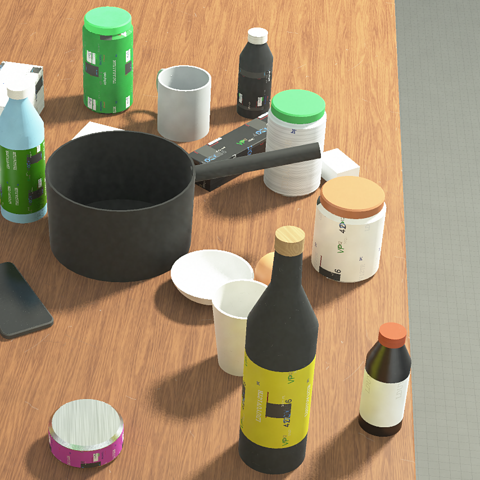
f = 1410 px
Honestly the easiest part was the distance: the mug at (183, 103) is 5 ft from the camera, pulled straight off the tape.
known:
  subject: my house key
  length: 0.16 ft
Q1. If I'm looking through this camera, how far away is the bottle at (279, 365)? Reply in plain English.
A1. The depth of the bottle at (279, 365) is 3.5 ft.

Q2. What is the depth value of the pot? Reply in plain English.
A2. The depth of the pot is 4.7 ft.

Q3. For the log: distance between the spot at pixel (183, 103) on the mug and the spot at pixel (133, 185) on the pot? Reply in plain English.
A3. Between the spot at pixel (183, 103) on the mug and the spot at pixel (133, 185) on the pot, the distance is 0.4 ft.

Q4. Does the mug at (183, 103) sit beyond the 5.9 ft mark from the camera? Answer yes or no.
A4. No.

